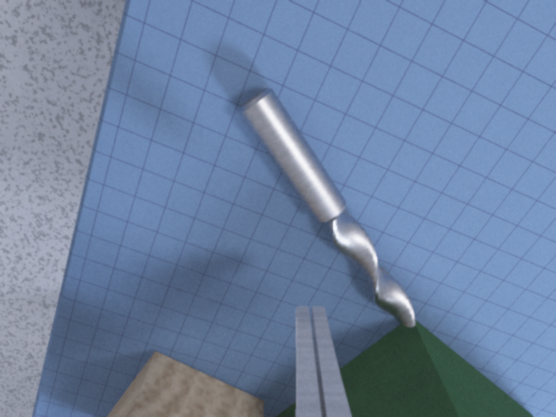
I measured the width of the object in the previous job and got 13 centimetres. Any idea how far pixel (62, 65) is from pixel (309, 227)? 75.5 centimetres
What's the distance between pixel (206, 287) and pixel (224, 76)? 8.3 centimetres
